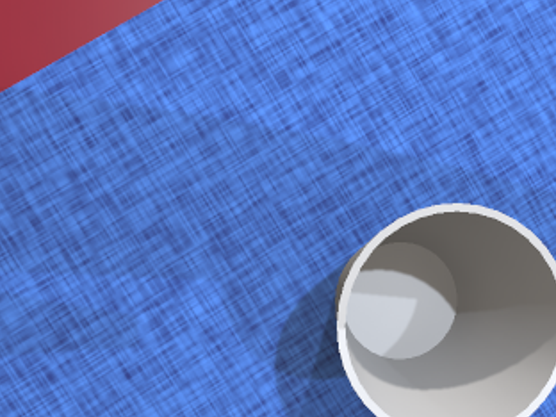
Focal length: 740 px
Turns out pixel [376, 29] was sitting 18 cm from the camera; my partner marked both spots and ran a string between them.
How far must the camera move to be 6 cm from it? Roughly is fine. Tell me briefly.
That comes to 12 cm.

